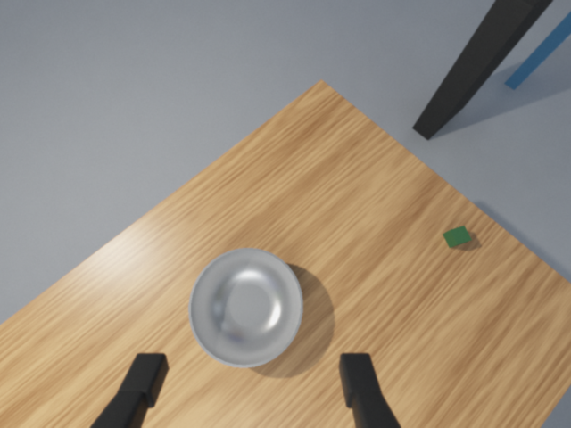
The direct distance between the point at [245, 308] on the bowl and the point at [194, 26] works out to 2030 millimetres.
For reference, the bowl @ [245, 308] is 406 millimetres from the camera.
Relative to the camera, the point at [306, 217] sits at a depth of 453 millimetres.
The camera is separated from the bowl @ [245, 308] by 406 millimetres.
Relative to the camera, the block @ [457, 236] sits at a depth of 418 millimetres.
